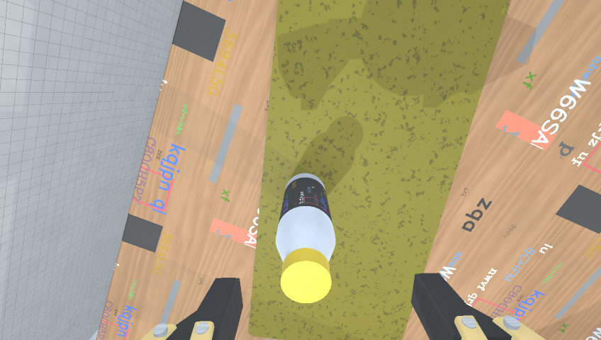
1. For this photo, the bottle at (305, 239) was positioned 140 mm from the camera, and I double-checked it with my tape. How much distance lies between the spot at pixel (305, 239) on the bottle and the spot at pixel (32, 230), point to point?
653 mm
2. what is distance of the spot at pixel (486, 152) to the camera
230 mm
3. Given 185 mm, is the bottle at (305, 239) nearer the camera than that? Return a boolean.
True
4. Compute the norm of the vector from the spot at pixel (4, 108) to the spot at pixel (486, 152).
617 mm
